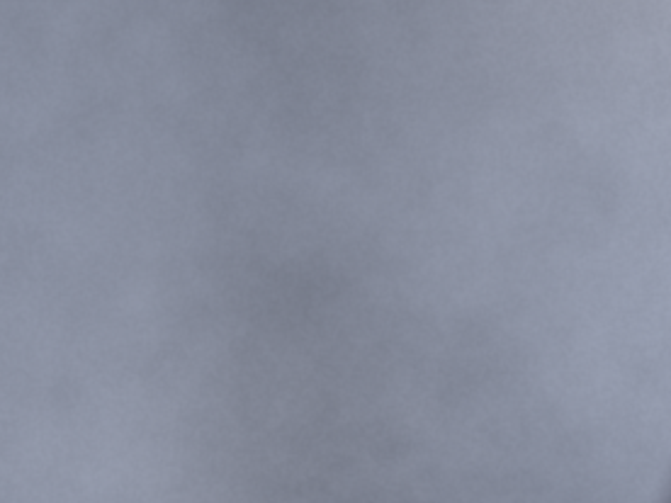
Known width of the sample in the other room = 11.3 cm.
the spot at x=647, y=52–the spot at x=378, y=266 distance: 5.9 cm
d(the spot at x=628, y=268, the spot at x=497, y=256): 2.2 cm
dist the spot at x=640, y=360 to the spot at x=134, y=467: 8.8 cm
